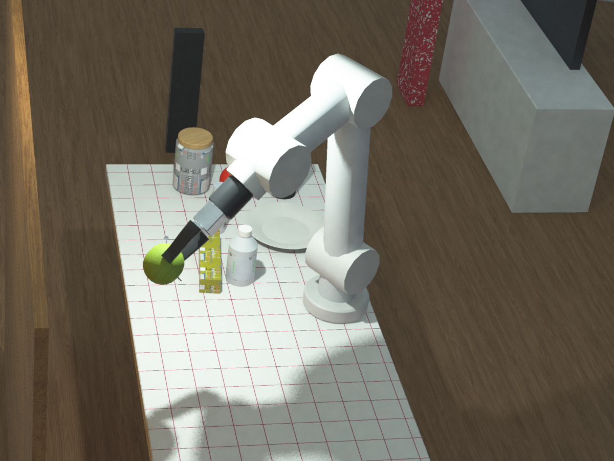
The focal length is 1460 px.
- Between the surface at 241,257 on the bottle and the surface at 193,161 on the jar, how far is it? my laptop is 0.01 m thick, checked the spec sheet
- About 0.37 m
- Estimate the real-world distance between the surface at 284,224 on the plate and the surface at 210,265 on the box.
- About 0.29 m
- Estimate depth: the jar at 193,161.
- About 3.41 m
